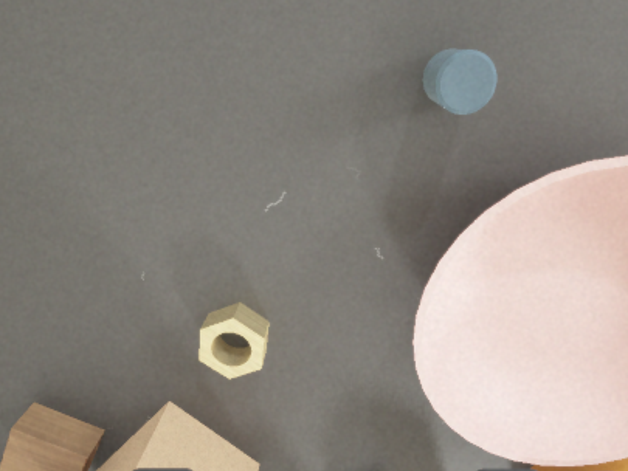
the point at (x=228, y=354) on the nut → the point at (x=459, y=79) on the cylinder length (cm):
13.7
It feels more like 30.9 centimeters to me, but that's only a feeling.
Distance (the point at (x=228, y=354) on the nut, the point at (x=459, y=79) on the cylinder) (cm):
13.7
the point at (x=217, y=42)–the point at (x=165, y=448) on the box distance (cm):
16
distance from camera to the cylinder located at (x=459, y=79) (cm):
14.1
